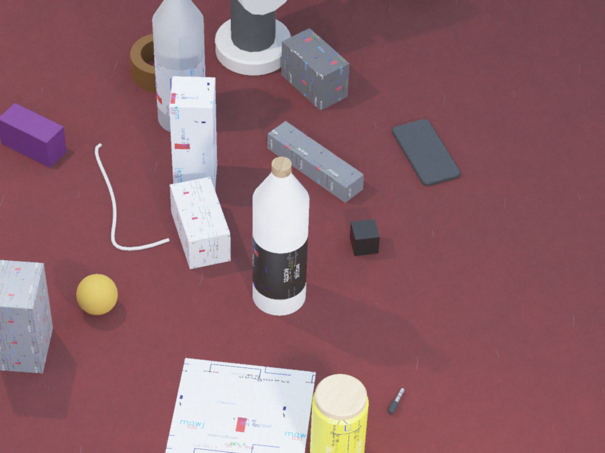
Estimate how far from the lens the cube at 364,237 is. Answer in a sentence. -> The distance from the camera to the cube at 364,237 is 2.77 meters.
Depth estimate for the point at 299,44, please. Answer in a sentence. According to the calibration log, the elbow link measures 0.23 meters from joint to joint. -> The distance between the lens and the point at 299,44 is 3.02 meters.
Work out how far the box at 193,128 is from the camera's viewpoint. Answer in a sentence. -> In camera coordinates, the box at 193,128 has a depth of 2.76 meters.
